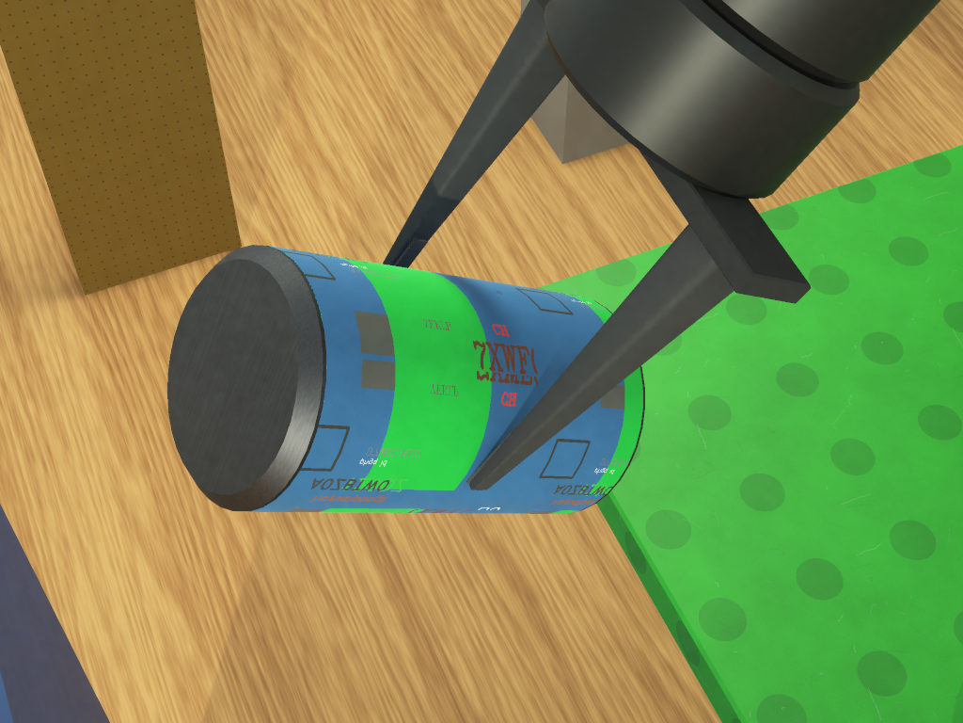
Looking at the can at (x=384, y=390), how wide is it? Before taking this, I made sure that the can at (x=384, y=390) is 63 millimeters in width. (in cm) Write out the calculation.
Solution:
Actual size = 6.3 cm (from the question)
So the width is 6.3 cm.
